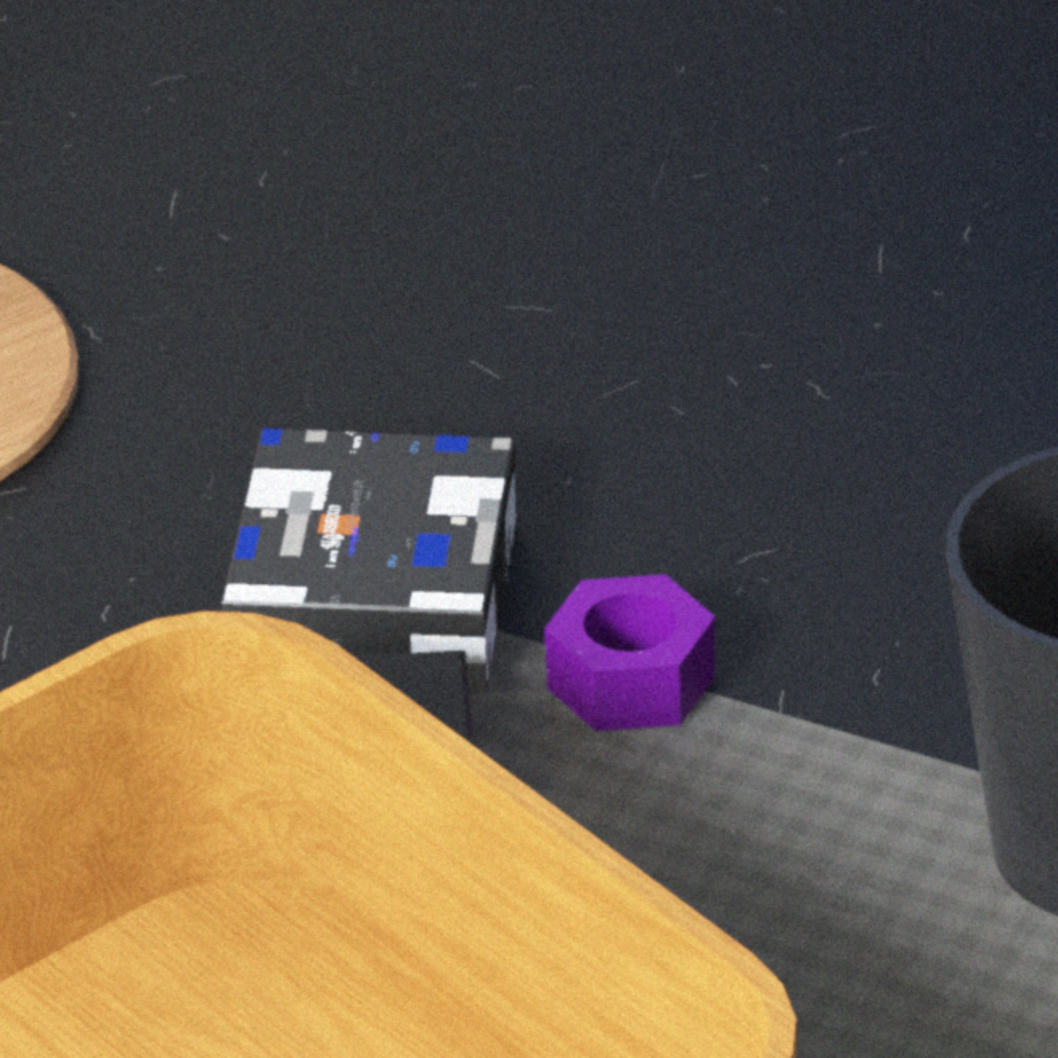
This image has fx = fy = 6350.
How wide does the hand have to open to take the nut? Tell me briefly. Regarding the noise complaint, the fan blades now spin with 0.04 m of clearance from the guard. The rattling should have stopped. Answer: The width across the nut works out to 0.04 m.
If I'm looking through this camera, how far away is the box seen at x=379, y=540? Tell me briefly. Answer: The distance between the lens and the box seen at x=379, y=540 is 1.67 m.
